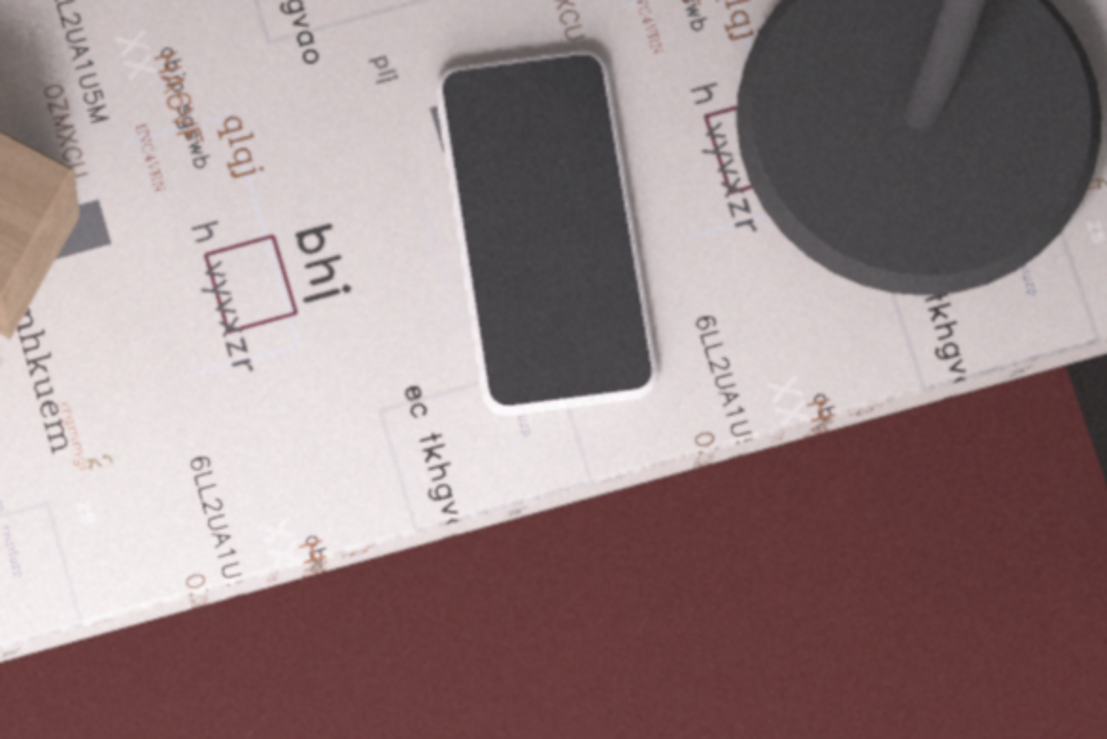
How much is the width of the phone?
about 0.07 m
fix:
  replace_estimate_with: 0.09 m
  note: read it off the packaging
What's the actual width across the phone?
0.09 m
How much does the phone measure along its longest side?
about 0.18 m
